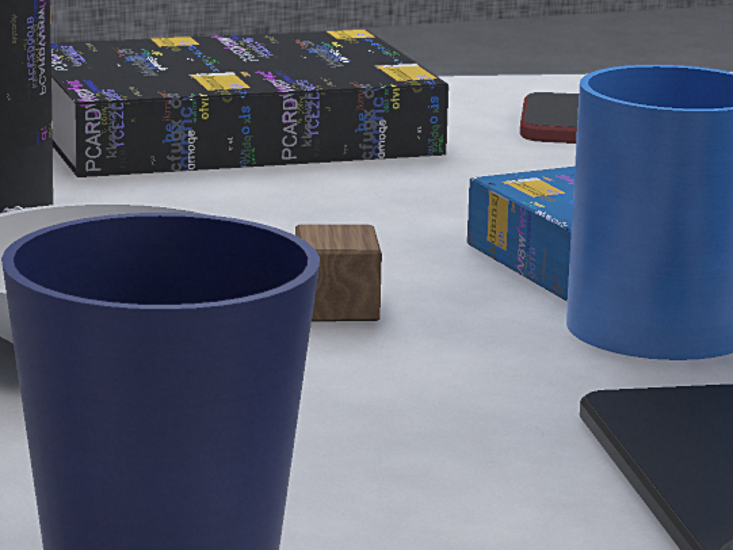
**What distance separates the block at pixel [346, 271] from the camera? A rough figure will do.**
89 cm

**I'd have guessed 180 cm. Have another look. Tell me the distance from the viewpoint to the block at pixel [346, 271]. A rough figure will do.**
89 cm

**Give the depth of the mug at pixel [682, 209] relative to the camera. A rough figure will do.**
85 cm

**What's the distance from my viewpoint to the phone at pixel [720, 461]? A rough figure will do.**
75 cm

